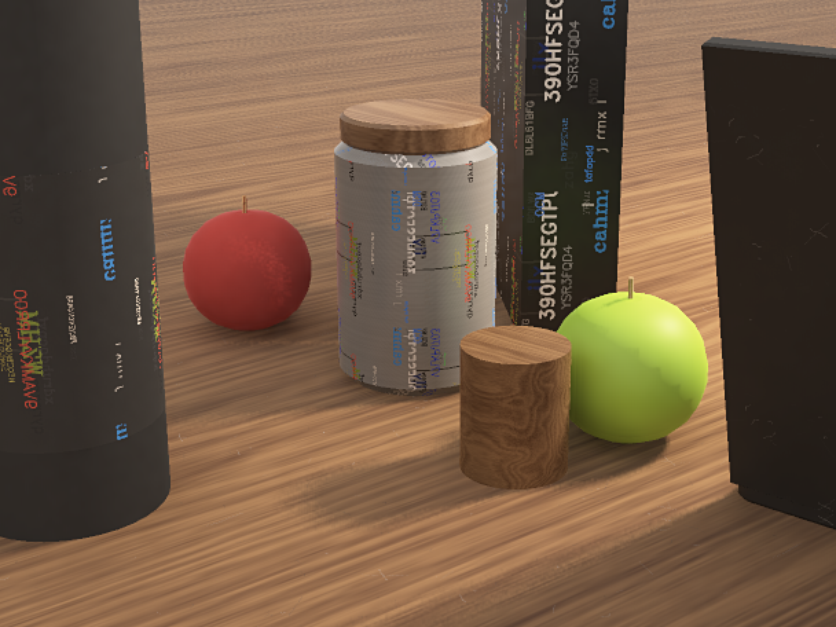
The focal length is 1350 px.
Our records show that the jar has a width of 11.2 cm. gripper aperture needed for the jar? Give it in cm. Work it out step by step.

True size = 11.2 cm (given)
There's nothing to calculate: the width is 11.2 cm.
